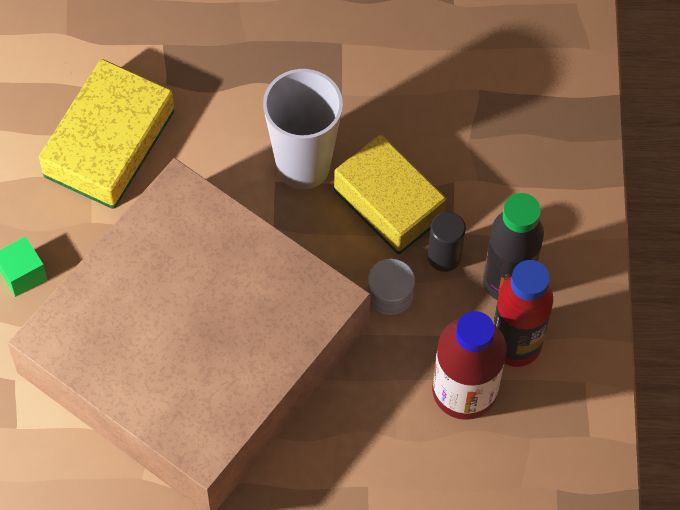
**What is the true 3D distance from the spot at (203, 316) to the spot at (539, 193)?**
About 0.33 meters, straight-line.

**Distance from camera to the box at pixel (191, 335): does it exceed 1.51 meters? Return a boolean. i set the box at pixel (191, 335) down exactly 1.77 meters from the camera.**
True

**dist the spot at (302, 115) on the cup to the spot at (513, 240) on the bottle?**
Straight line: 0.24 meters.

